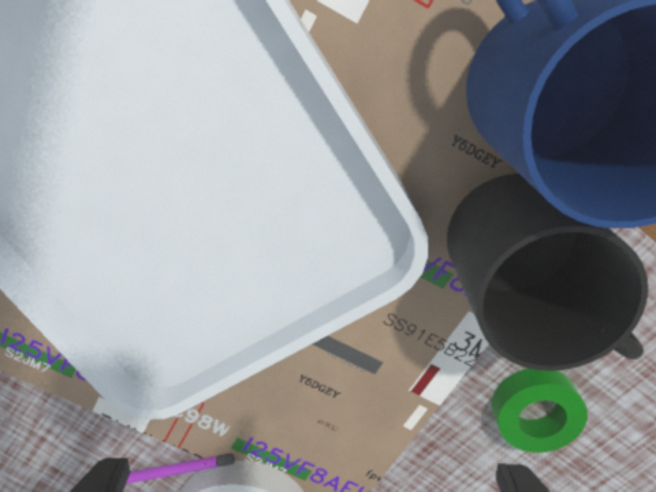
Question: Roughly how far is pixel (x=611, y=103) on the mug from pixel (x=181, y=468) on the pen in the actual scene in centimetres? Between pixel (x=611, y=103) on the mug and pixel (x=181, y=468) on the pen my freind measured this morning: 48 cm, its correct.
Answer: 48 cm

